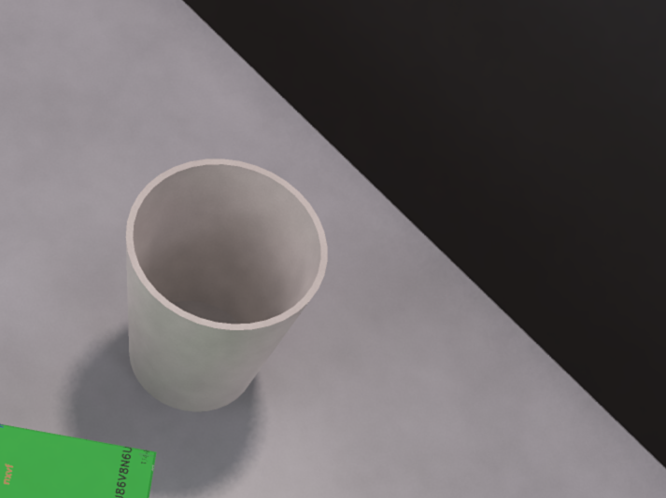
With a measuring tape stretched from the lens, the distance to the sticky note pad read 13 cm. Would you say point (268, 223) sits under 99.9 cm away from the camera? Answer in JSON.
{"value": true}
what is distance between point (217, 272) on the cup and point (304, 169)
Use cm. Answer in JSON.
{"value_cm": 10.6}
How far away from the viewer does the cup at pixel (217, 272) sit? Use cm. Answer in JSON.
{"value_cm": 77}
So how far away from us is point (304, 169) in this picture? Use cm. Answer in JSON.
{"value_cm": 85.2}
